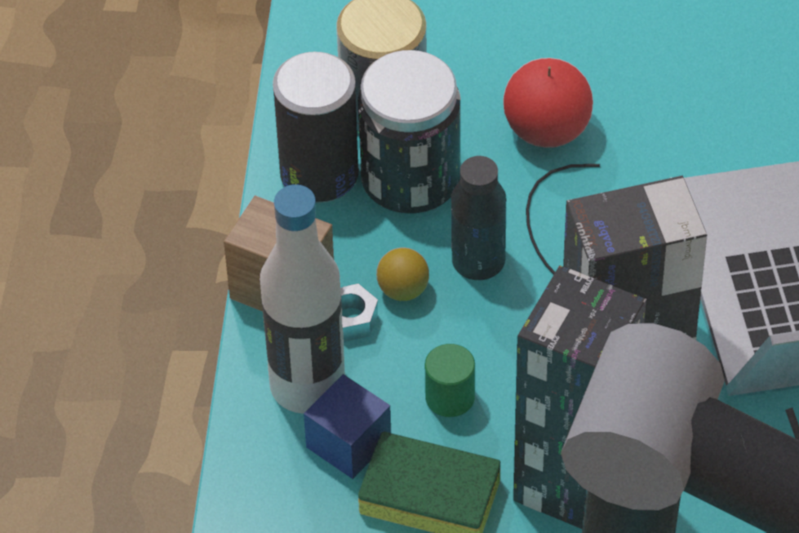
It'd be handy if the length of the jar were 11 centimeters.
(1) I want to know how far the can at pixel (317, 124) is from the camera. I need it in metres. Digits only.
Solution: 2.33
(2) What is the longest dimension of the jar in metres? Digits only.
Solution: 0.14
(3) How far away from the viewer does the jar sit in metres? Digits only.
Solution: 2.33
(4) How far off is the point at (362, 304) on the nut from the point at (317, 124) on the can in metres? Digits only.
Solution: 0.15
